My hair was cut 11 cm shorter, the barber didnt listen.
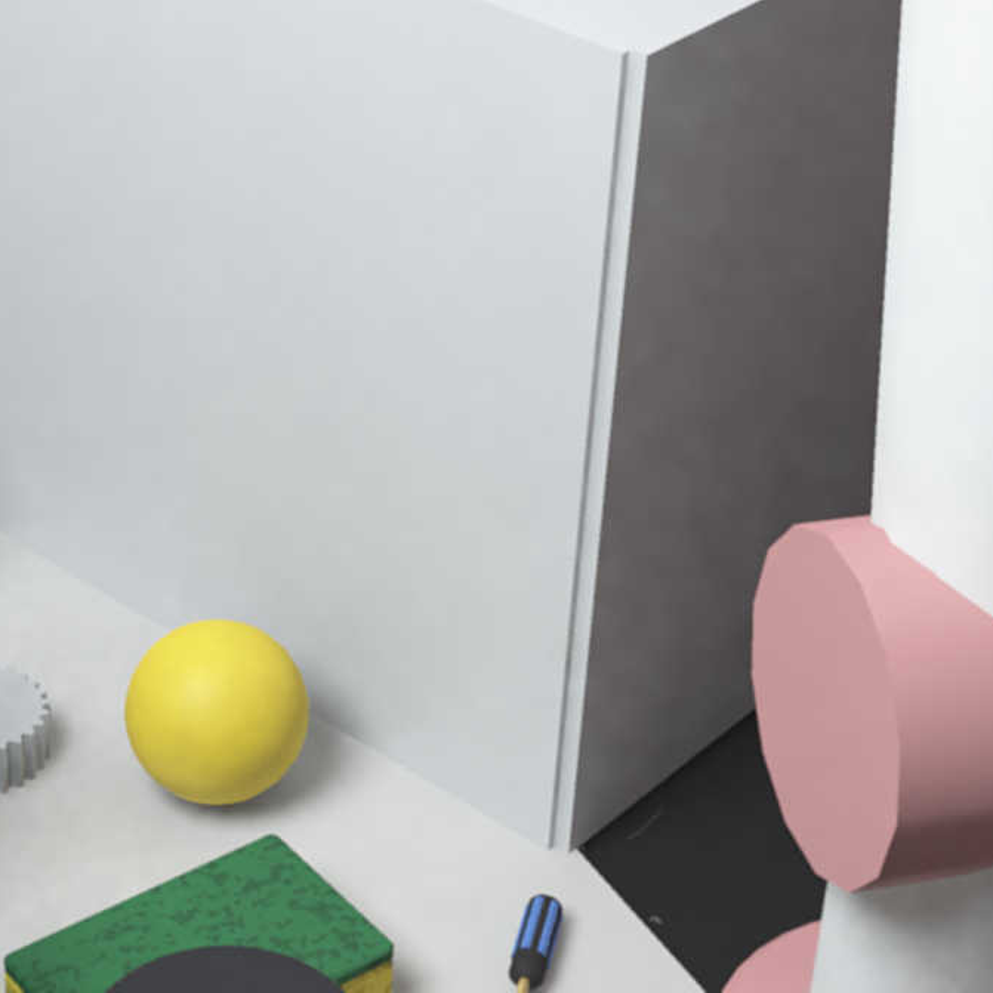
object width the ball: 6.5 cm.
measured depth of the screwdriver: 94.4 cm.
